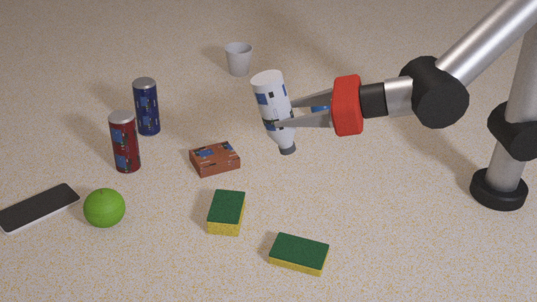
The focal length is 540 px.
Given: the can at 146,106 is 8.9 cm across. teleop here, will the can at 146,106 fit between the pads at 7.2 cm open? No.
